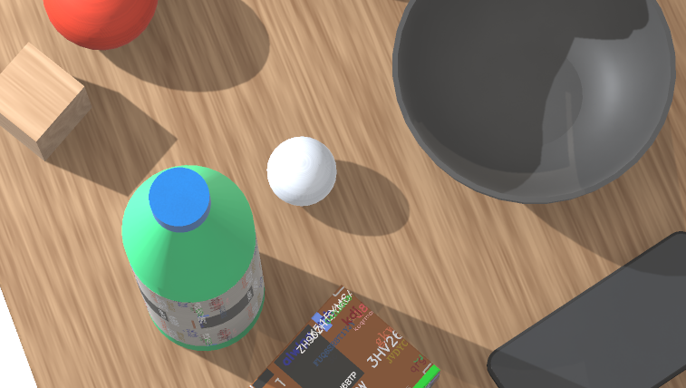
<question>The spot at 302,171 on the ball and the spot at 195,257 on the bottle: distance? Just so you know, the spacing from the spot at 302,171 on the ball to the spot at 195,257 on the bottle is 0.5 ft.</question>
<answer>0.5 ft.</answer>
